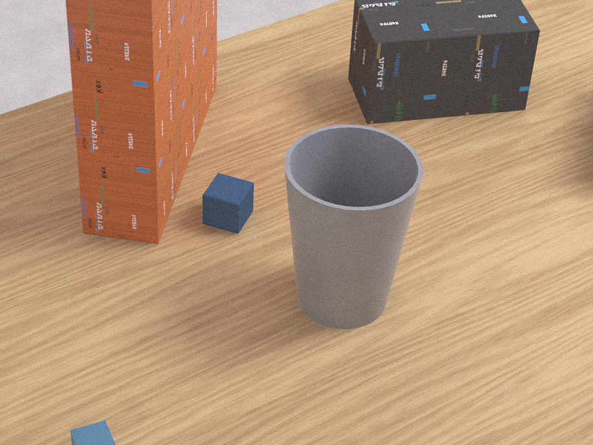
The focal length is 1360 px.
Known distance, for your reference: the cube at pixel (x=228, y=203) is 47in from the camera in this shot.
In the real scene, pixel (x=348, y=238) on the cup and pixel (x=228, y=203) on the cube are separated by 7.1in, point to point.
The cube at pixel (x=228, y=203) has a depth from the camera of 47in.
